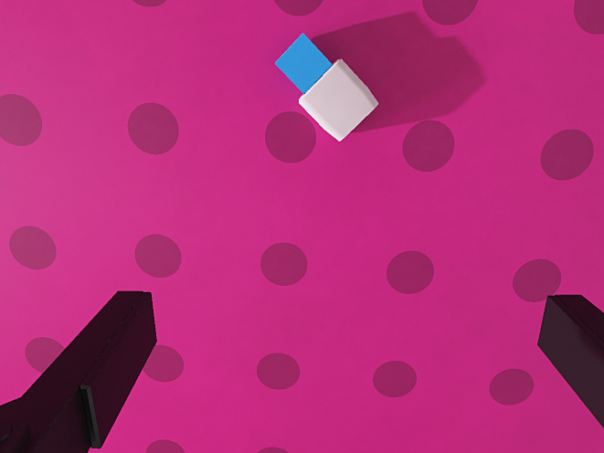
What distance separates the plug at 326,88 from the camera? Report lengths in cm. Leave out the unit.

14.5

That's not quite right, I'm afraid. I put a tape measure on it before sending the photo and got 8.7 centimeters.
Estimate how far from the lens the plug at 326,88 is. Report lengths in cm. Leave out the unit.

8.7

